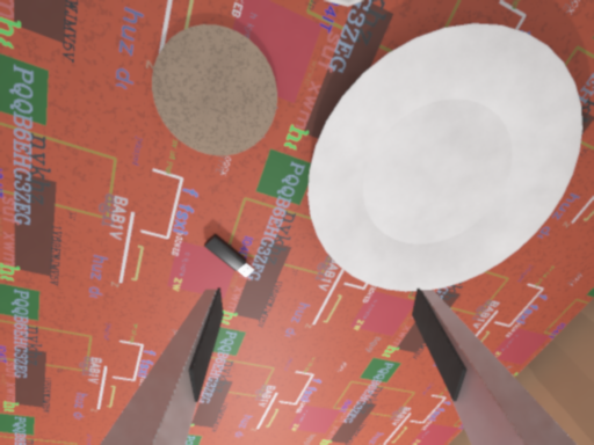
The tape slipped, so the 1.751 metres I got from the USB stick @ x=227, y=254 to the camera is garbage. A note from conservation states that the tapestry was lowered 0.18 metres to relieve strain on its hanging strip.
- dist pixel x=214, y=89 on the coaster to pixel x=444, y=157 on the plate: 0.203 metres.
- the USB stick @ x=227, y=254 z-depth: 0.303 metres.
